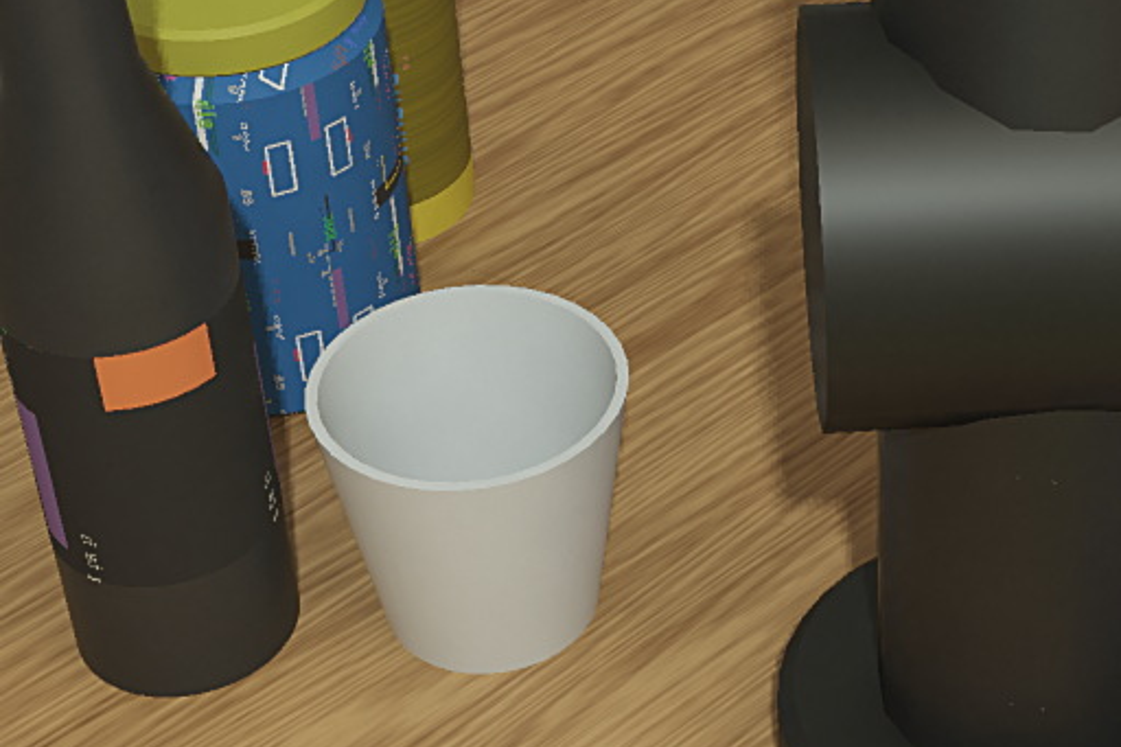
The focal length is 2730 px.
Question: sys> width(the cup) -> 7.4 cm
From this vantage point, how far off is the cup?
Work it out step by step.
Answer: Real size ≈ 7.4 cm (as stated)
Endpoints: (351, 528), (623, 419)
Size in the image = √((623 - 351)² + (528 - 419)²) = 293 px
Distance from the camera = focal length × real size / size in the image = 2730 × 7.4 / 293 = 68.9 cm
